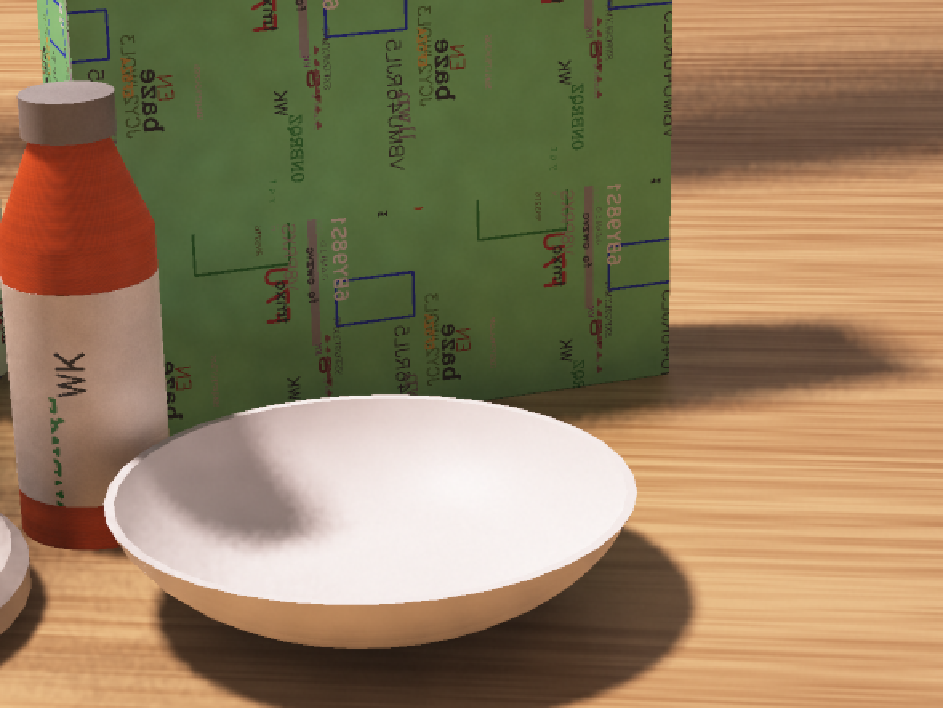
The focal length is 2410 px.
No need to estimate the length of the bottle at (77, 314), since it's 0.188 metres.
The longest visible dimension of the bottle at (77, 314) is 0.188 metres.
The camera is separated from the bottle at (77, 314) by 0.946 metres.
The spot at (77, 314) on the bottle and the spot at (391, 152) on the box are 0.191 metres apart.
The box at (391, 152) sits 1.07 metres from the camera.
